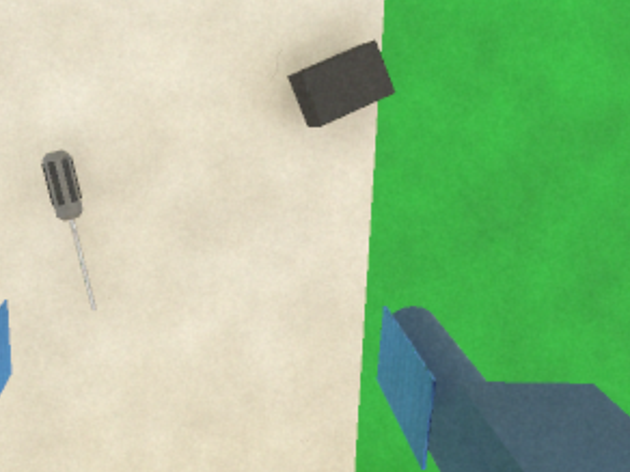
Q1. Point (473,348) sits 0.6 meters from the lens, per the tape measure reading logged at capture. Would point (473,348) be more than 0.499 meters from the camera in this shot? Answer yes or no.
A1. yes

